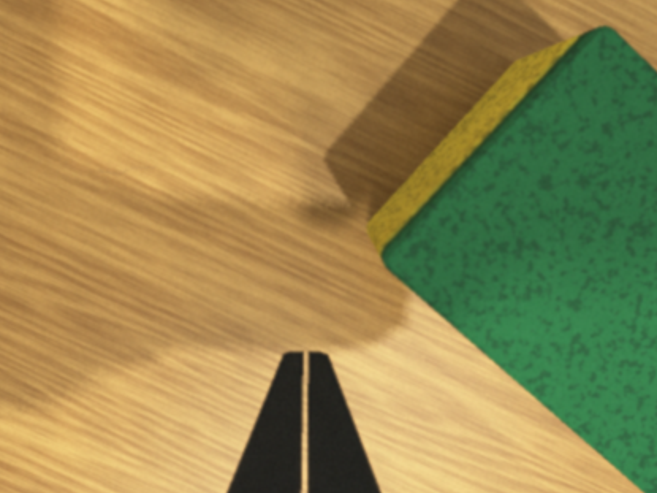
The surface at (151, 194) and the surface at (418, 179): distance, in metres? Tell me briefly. Roughly 0.074 metres.
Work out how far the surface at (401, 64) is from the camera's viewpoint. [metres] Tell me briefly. Roughly 0.134 metres.
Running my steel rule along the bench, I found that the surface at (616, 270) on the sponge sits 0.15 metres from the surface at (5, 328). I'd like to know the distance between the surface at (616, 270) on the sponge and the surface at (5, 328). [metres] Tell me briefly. Using the given value, 0.15 metres.
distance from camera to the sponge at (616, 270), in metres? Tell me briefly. 0.096 metres from the camera.
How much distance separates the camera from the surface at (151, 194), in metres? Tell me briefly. Depth: 0.129 metres.
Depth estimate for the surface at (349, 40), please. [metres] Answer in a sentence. It's 0.122 metres away.
